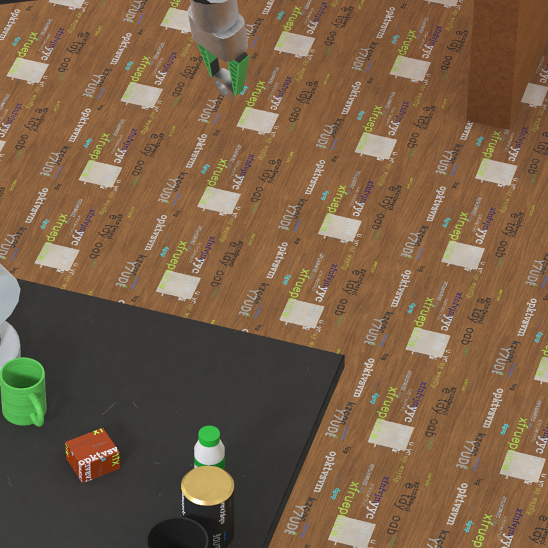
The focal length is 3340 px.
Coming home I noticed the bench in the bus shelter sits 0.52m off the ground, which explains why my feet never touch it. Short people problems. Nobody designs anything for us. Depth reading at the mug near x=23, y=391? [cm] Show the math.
Actual size: about 9.8 cm
Edges: (21, 357), (25, 424)
Size in the image = sqrt((25 - 21)^2 + (424 - 357)^2) = 67 px
Distance from the camera = focal length * actual size / size in the image = 3340 * 9.8 / 67 = 488.5 cm
